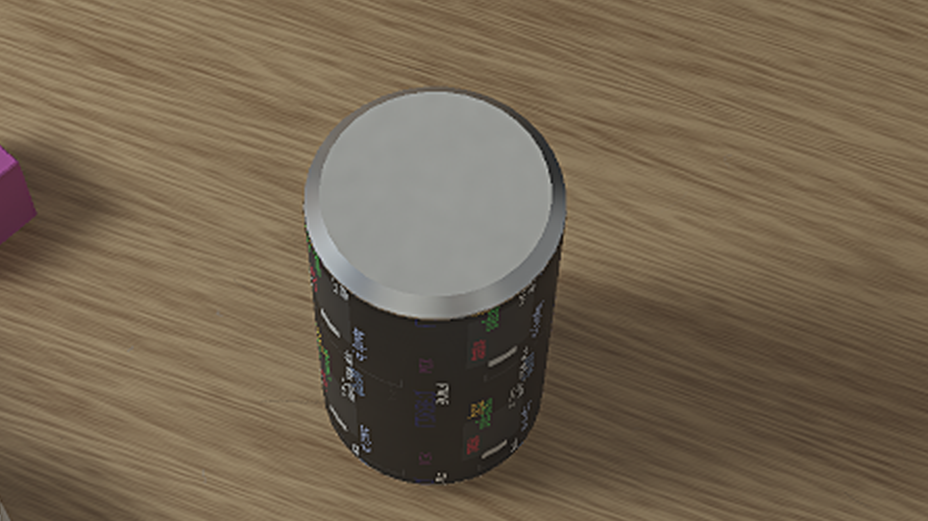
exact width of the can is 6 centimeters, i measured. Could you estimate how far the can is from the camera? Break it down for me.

Real size ≈ 6.0 cm (your figure)
Edges: (311, 286), (555, 286)
Size in pixels = 555 − 311 = 244 px
Focal length ≈ 2110 px
Distance = focal length × real size / size in pixels = 2110 × 6.0 / 244 = 51.9 cm
